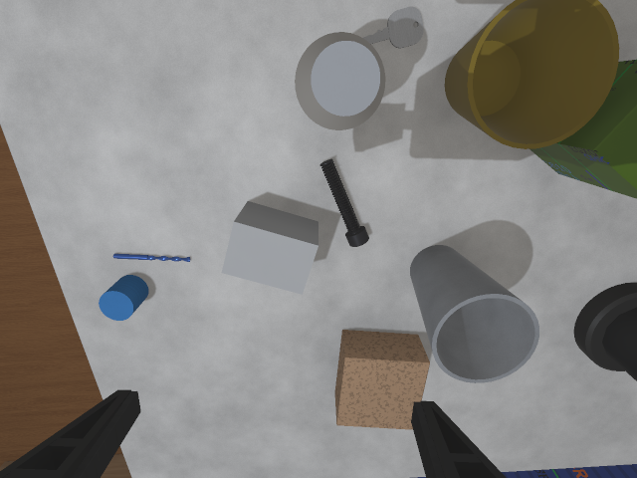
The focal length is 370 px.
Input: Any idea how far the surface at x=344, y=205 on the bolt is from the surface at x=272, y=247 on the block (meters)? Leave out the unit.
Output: 0.074
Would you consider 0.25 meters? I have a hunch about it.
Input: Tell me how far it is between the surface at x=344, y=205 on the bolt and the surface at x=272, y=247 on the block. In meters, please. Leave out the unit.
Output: 0.074
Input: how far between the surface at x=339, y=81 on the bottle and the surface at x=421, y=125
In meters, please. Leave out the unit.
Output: 0.161
